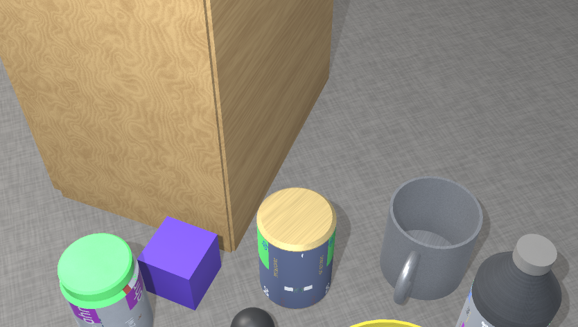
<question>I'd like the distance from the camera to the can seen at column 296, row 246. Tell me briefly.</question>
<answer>Along the camera's viewing axis, the can seen at column 296, row 246 is 0.582 m out.</answer>
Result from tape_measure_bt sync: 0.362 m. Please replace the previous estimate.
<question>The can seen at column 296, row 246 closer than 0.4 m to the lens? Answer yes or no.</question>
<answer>Yes</answer>
